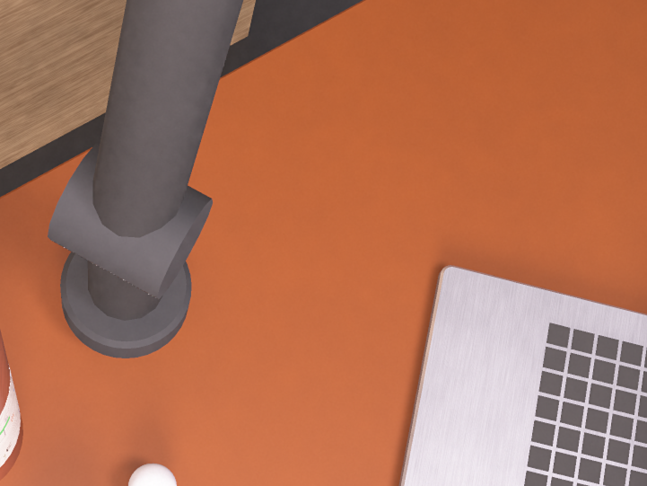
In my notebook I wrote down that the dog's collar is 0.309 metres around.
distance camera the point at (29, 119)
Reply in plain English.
The point at (29, 119) is at a depth of 1.798 metres.

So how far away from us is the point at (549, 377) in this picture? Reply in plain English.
The distance from the camera to the point at (549, 377) is 1.003 metres.

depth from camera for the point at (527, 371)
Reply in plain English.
The camera sees the point at (527, 371) at a depth of 1.002 metres.

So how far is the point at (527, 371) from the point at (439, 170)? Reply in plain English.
Going straight from the point at (527, 371) to the point at (439, 170) covers 0.172 metres.

